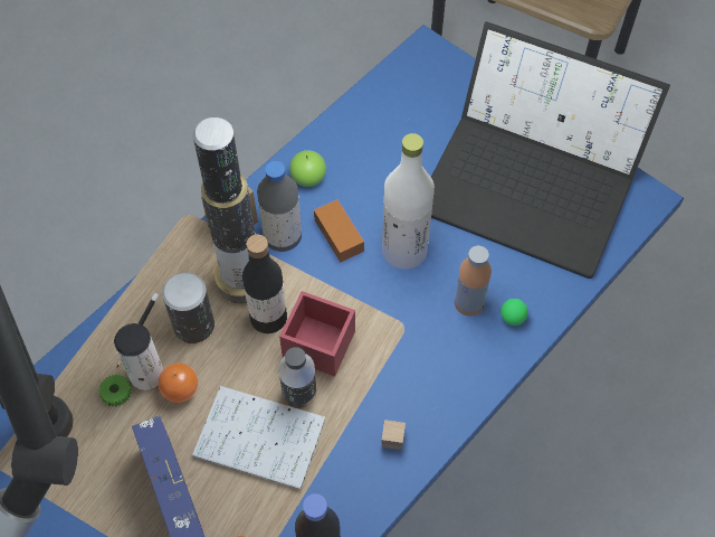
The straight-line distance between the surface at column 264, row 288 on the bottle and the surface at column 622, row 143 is 0.7 metres.
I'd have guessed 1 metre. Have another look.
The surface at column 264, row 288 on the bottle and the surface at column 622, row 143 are 0.7 metres apart.
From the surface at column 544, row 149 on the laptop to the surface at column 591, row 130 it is 0.1 metres.
